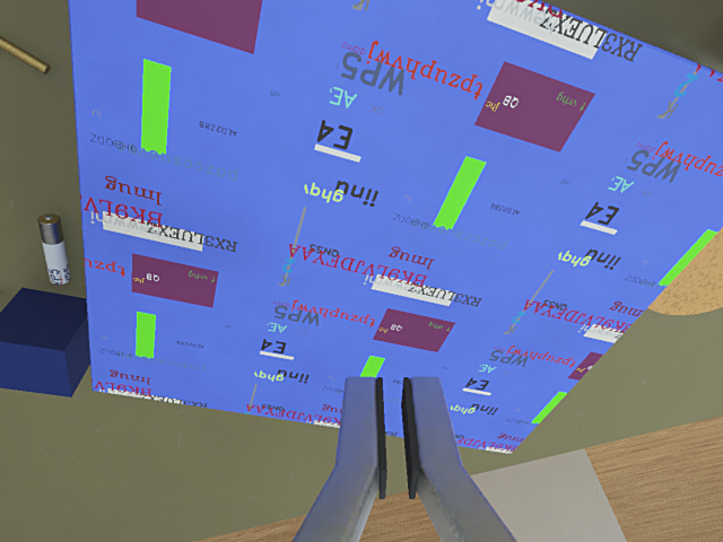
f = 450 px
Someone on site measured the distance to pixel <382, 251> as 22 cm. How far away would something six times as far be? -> 132 cm
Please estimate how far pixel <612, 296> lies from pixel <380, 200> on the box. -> 14 cm
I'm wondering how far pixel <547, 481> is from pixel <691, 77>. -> 182 cm
